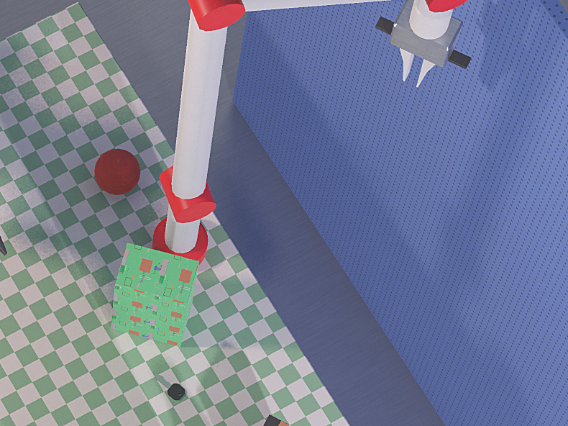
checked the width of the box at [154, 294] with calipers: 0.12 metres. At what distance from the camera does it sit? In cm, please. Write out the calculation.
Physical size = 12.0 cm, as given
Opposite edges: (115, 284), (191, 304)
Size in the image = √((191 - 115)² + (304 - 284)²) = 79 px
Focal length ≈ 2780 px
Depth = focal length × physical size / size in the image = 2780 × 12.0 / 79 = 422.3 cm
